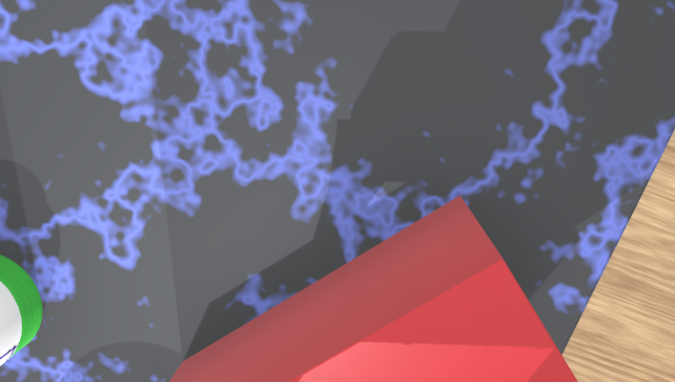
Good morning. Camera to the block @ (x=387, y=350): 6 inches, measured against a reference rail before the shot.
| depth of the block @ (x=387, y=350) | 6 inches |
